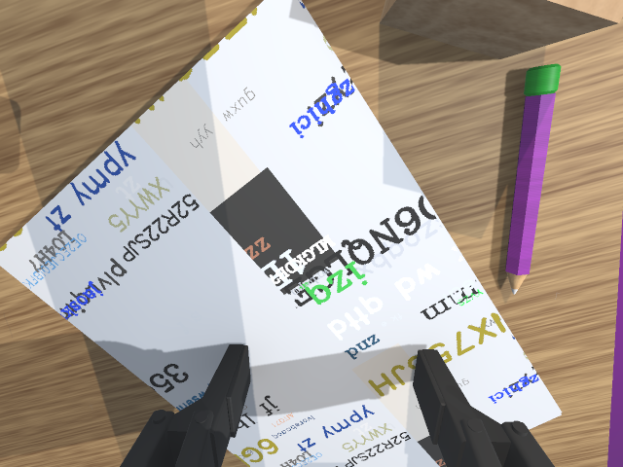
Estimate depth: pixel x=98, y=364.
0.17 metres
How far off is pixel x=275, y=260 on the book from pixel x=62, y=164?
0.1 metres
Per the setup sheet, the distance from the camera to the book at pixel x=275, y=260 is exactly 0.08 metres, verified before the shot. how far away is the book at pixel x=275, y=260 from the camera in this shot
0.08 metres
